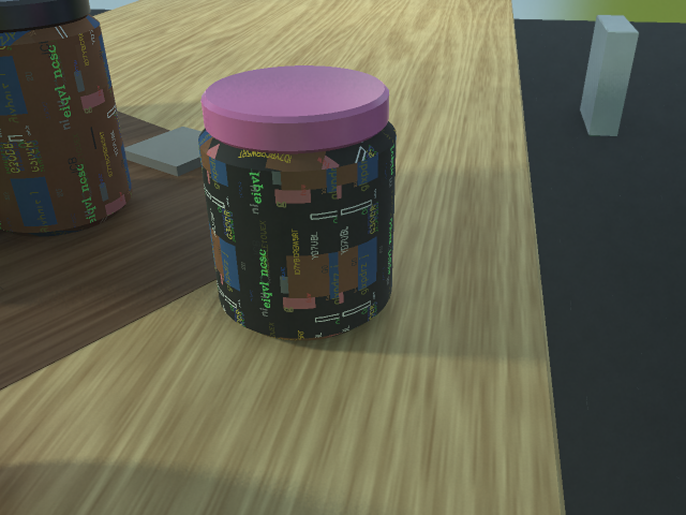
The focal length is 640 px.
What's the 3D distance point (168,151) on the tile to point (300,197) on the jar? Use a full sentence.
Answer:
Measured in 3D, the distance from point (168,151) on the tile to point (300,197) on the jar is 0.262 m.
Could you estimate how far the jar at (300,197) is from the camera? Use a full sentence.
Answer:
Relative to the camera, the jar at (300,197) sits at a depth of 0.253 m.
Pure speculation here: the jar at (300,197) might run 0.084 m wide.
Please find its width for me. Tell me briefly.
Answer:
The jar at (300,197) has a width of 0.082 m.
